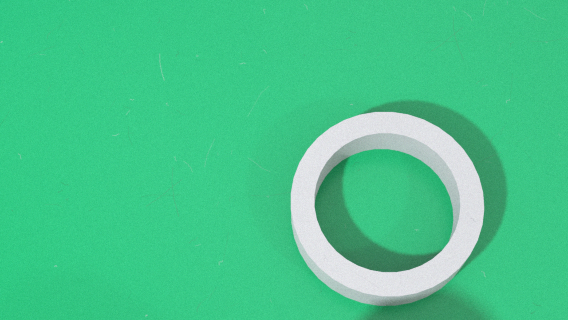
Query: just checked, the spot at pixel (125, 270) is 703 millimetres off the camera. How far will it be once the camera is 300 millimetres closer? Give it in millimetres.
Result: 403 millimetres
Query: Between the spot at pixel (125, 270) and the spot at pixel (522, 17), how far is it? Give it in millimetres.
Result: 372 millimetres
